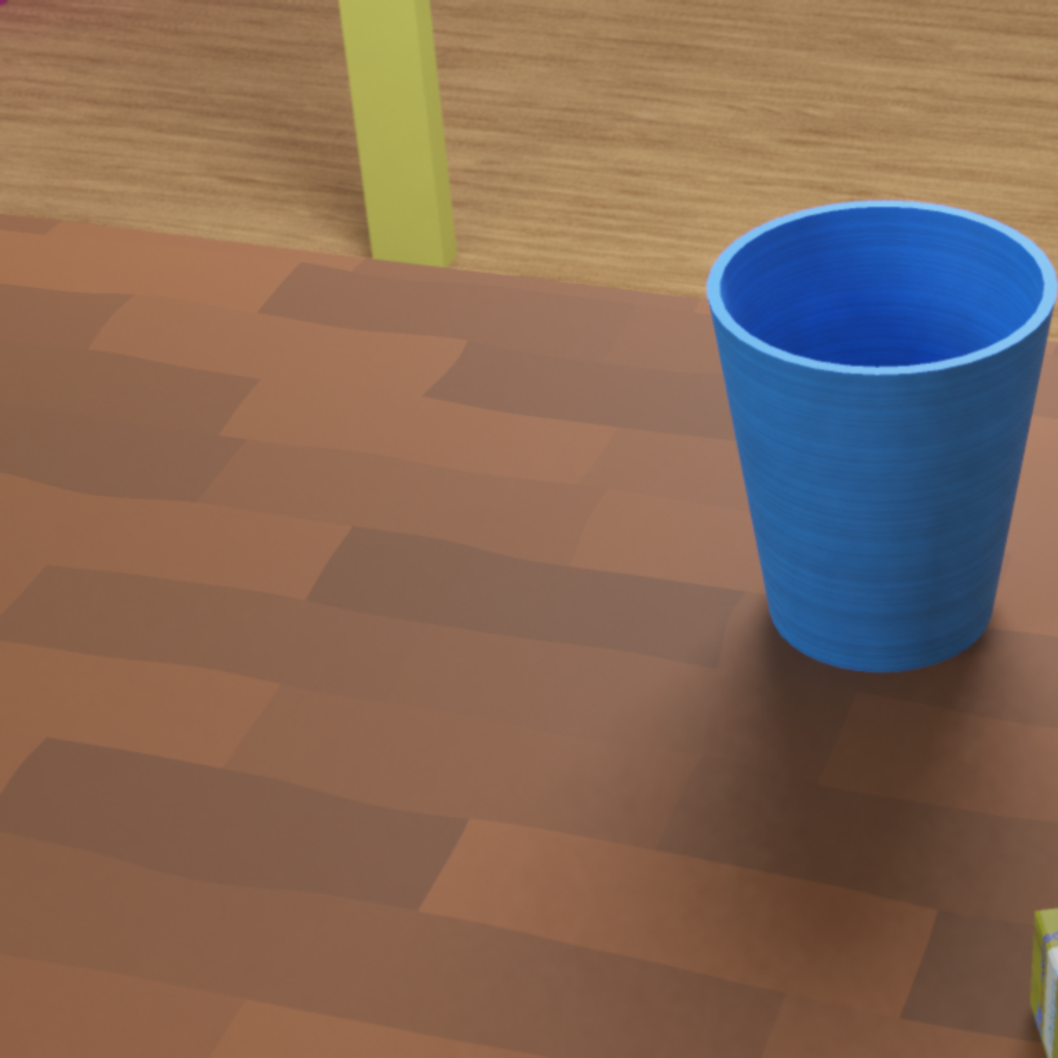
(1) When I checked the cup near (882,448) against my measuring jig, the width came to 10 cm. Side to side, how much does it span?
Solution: 10 cm
